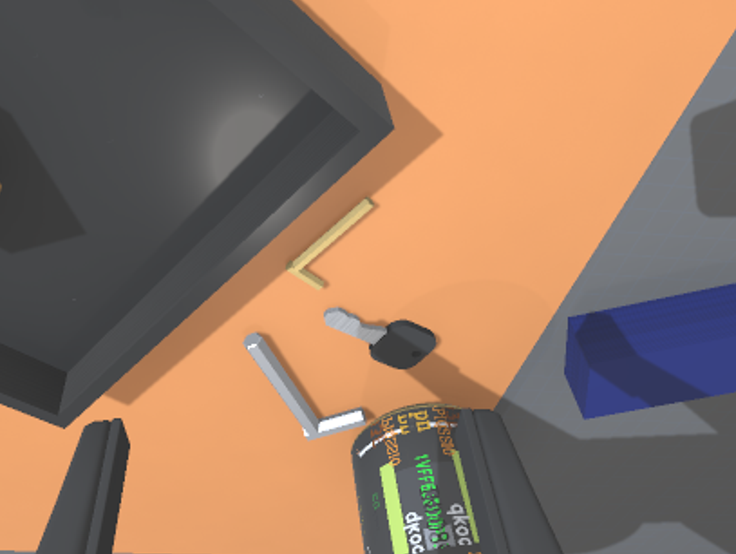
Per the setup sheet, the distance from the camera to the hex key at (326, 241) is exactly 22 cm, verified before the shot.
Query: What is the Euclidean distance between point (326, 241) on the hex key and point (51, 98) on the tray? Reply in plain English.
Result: I get 9.2 cm.
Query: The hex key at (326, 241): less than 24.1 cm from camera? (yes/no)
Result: Yes.
